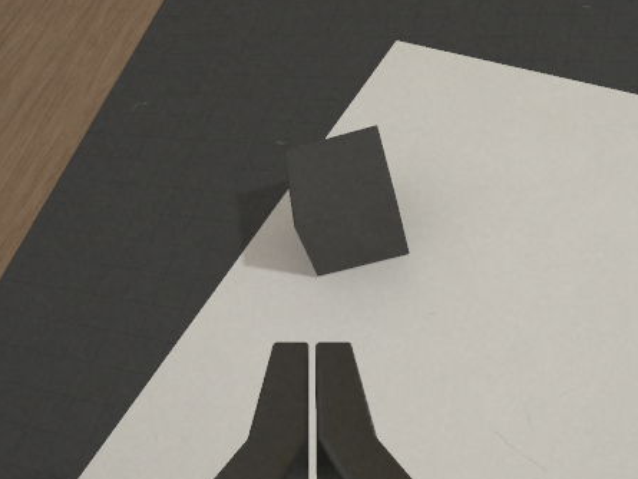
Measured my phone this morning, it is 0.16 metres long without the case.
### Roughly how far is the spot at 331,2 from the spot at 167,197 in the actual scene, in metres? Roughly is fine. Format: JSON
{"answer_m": 0.16}

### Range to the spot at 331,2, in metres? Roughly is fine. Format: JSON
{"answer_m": 0.4}

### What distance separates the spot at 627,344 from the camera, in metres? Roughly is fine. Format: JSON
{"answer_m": 0.25}

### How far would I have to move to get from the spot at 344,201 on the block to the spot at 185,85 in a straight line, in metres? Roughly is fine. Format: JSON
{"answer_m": 0.17}

